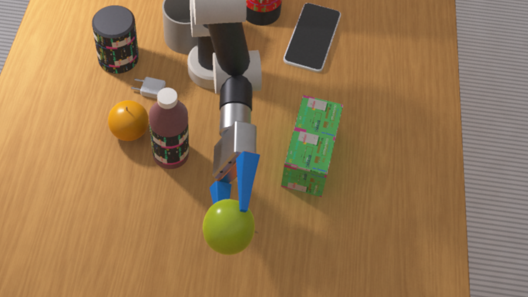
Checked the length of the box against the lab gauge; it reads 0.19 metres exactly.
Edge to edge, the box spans 0.08 metres.
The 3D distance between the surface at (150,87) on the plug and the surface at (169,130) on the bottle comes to 0.24 metres.
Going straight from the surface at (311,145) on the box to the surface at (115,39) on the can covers 0.47 metres.
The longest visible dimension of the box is 0.19 metres.
